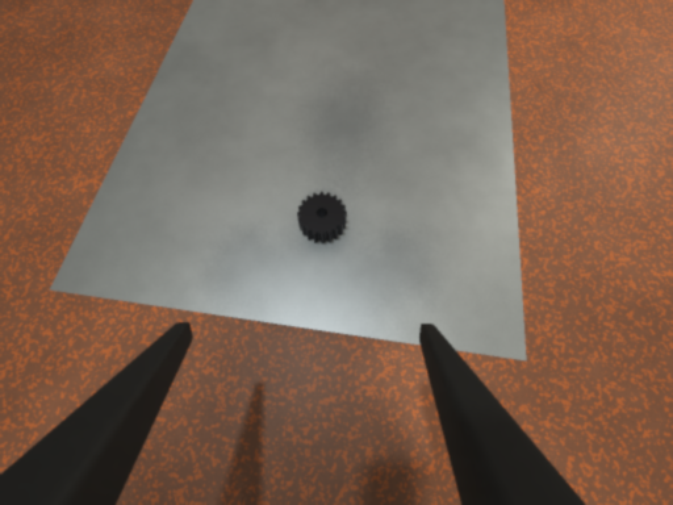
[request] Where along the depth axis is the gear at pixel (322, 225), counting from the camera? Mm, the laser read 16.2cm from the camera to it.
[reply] 16.2cm.
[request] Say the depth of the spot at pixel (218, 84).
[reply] 21.2cm.
